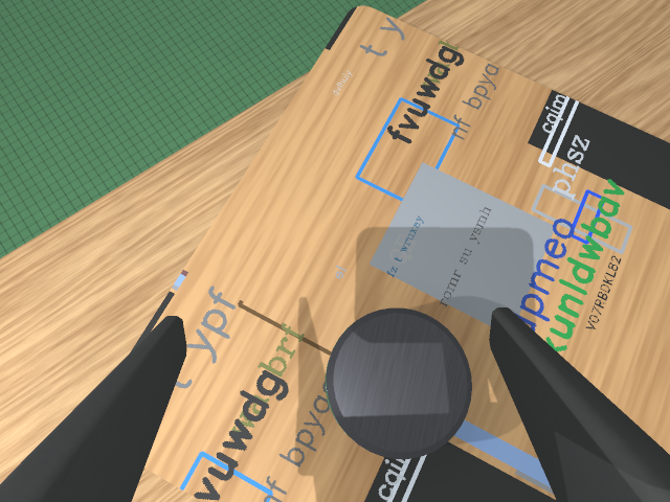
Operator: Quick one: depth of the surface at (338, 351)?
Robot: Approx. 28.6 cm.
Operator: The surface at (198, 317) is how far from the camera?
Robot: Approx. 32.3 cm.
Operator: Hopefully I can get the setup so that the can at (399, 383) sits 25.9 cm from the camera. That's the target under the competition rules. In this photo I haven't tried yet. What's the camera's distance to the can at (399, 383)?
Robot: Approx. 28.2 cm.
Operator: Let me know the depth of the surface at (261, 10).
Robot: Approx. 151.3 cm.
